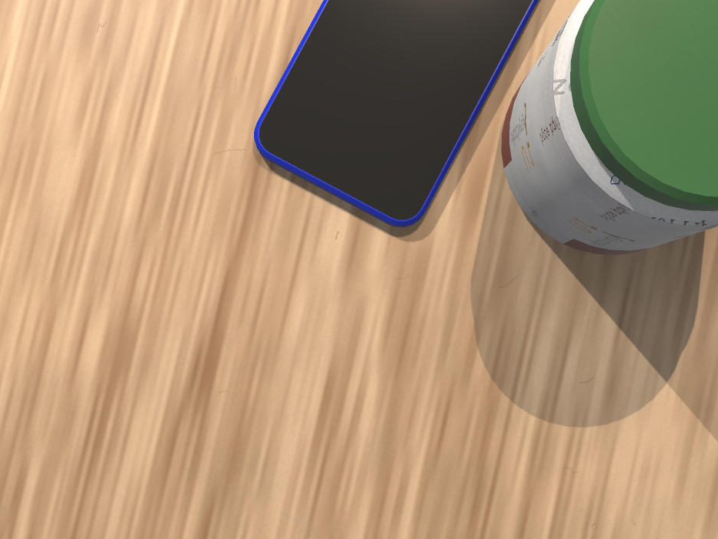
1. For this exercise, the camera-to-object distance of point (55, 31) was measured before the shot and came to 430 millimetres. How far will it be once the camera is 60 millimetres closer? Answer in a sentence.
Going by the figure you gave, it's 370 millimetres.
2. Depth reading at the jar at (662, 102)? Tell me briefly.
302 millimetres.
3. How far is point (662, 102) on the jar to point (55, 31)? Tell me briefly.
249 millimetres
